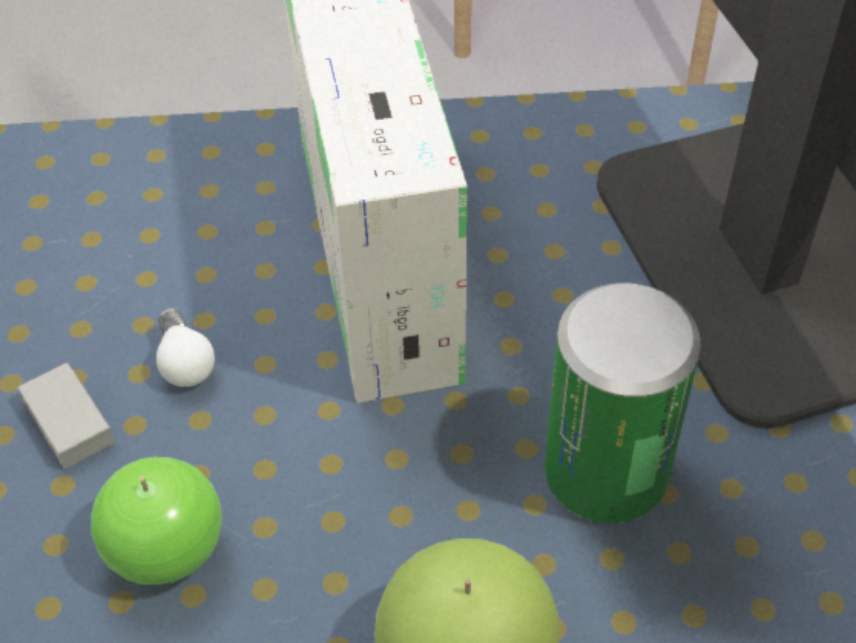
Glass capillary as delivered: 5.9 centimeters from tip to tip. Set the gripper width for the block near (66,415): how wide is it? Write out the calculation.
Distance ≈ 68.7 cm
Edges: (42, 429), (91, 399)
Size in the image = √((91 - 42)² + (429 - 399)²) = 57 px
Focal length ≈ 1290 px
Actual size = distance · size in the image / focal length = 68.7 · 57 / 1290 = 3.0 cm
